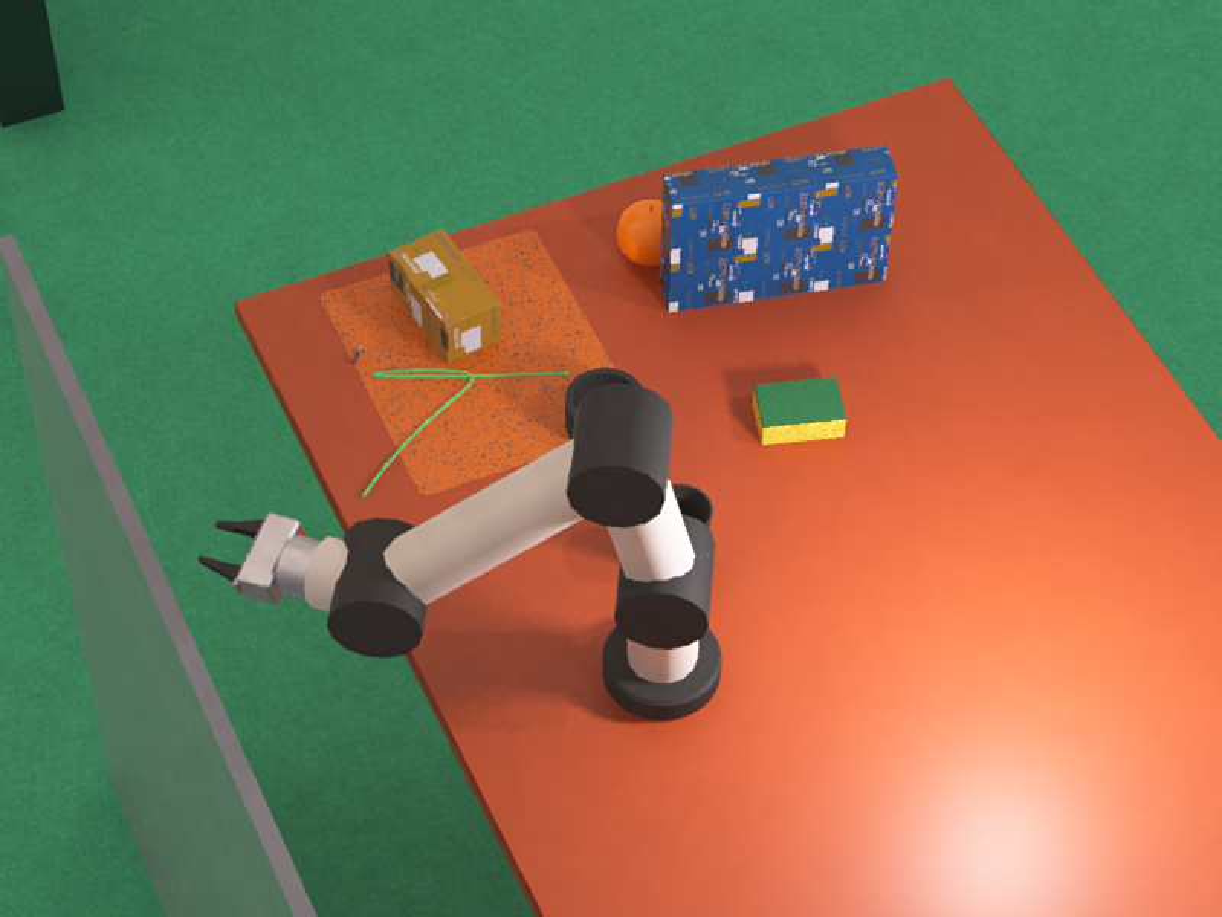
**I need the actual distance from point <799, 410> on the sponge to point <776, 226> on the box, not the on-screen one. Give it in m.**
The distance is about 0.23 m.

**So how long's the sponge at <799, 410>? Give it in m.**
Around 0.1 m, longest side.

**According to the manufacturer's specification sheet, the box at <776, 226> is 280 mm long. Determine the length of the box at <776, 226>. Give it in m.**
Using the given value, 0.28 m.

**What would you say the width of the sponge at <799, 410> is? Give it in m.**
0.07 m wide.

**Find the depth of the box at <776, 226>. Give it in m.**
That's 3.59 m.

